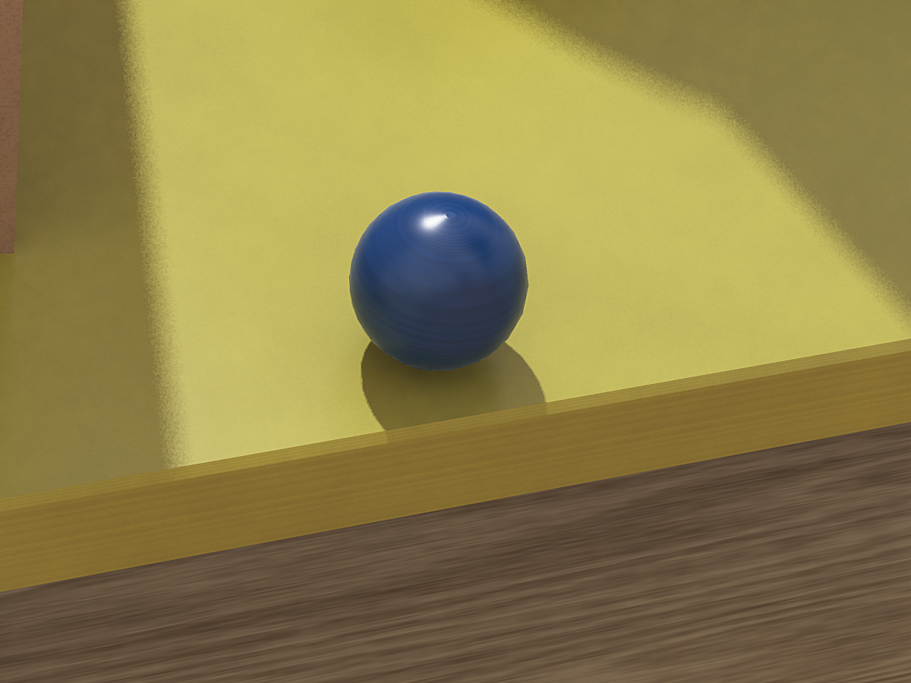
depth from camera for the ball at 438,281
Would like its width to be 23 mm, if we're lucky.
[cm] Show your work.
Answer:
True size ~ 3.9 cm
Opposite edges: (358, 321), (518, 241)
Size in the image = sqrt((518 - 358)**2 + (321 - 241)**2) = 179 px
Focal length ~ 2880 px
Depth = focal length * true size / size in the image = 2880 * 3.9 / 179 = 62.7 cm
